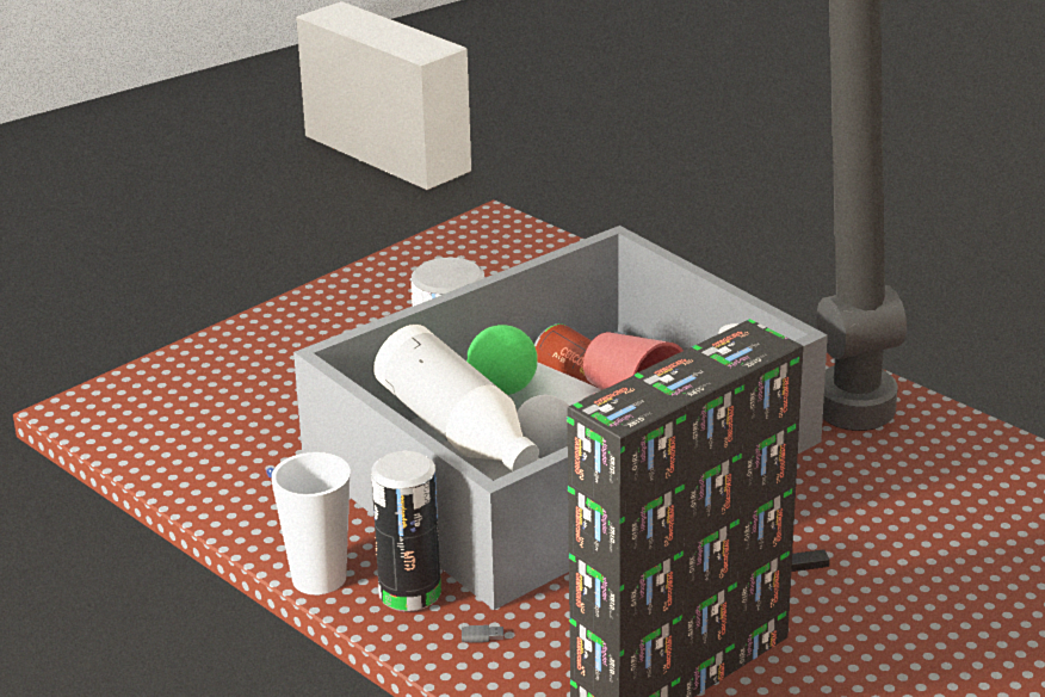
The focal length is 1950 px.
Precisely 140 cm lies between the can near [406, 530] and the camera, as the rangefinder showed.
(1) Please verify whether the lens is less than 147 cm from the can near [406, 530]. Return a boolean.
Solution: True
